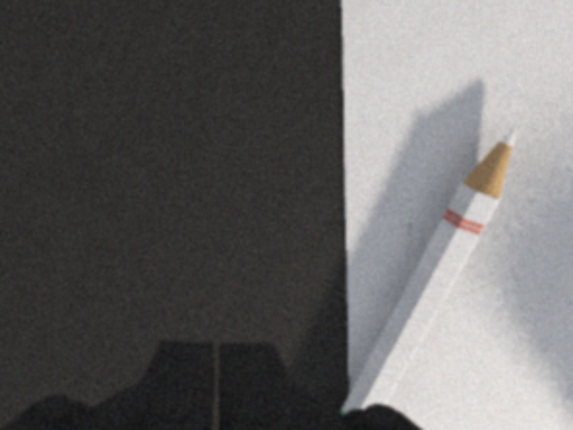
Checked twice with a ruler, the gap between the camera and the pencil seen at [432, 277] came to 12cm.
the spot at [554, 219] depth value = 13cm.
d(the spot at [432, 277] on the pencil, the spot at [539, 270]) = 2cm.
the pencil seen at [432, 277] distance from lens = 12cm.
